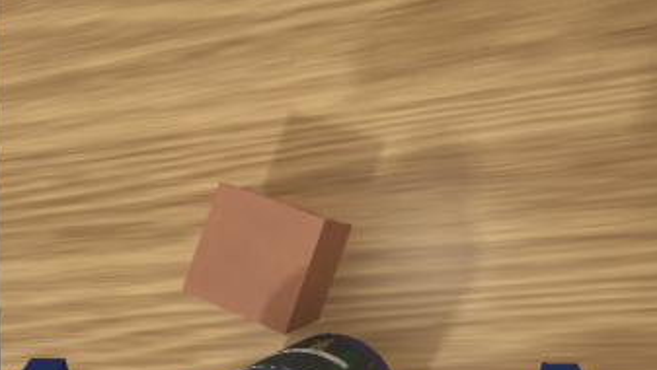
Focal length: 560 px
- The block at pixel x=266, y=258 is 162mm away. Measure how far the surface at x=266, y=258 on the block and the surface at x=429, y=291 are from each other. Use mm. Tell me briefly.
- I get 57mm.
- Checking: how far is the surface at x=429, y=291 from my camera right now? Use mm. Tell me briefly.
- 183mm from the camera.
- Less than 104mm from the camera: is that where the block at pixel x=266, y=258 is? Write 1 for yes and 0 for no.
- 0
